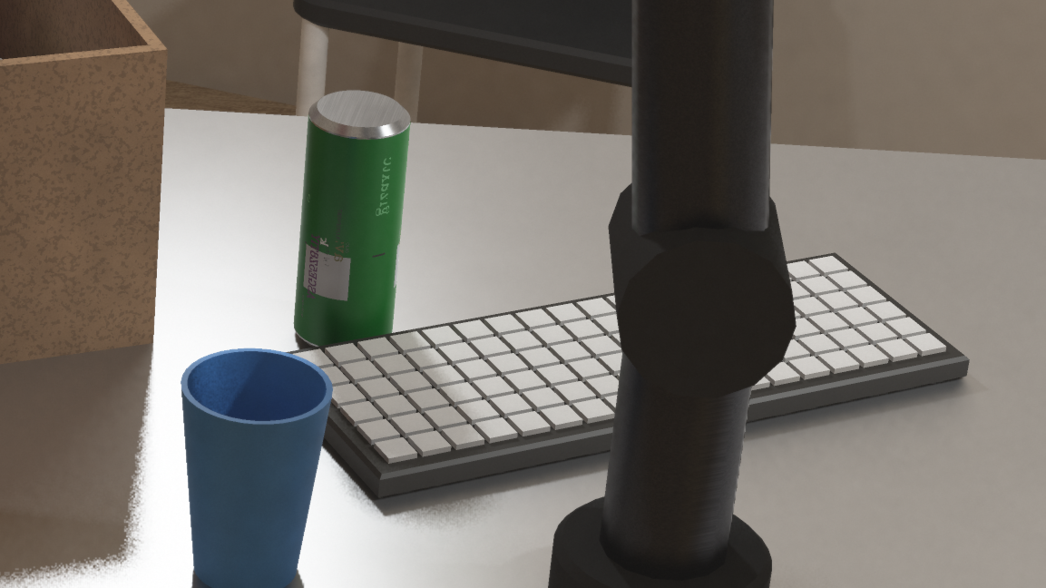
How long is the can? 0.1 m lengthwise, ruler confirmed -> 0.1 m.
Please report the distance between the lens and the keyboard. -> Approx. 1.28 m.
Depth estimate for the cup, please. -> Approx. 1.11 m.
